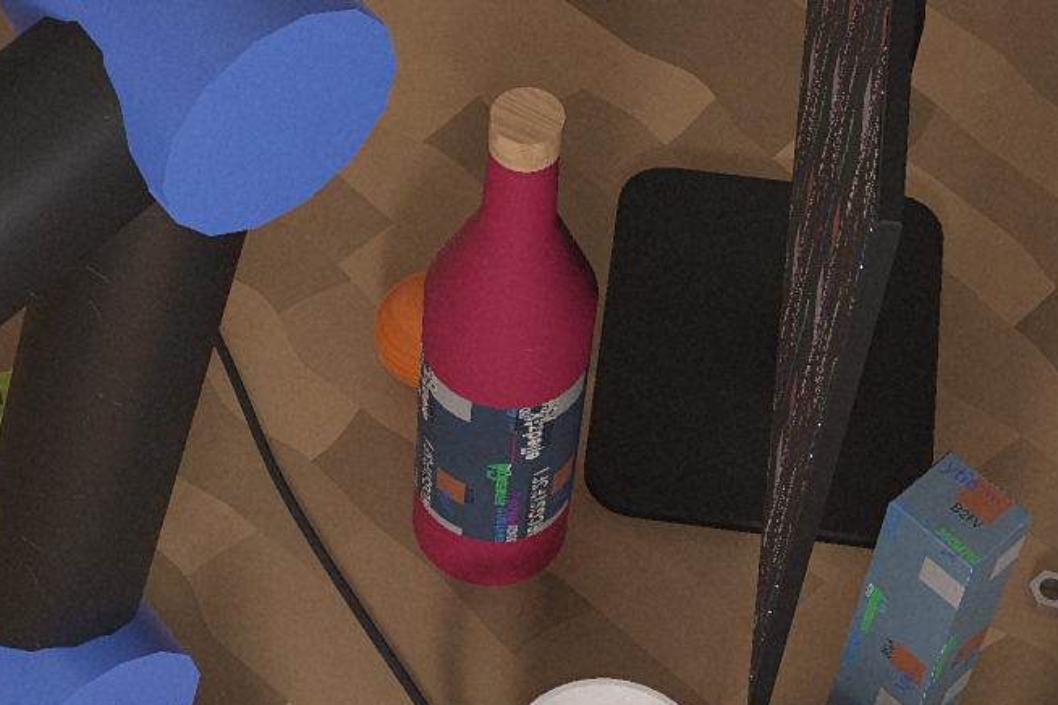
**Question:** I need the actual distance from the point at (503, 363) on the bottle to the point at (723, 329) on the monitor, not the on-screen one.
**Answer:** 10.3 in

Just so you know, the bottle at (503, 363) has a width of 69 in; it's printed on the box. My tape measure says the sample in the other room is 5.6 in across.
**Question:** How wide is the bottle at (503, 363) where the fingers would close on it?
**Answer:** It looks closer to 2.9 in, so I'd double-check that 69 in.

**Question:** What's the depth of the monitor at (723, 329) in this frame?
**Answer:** 55.7 in

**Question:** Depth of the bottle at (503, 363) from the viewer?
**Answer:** 46.9 in

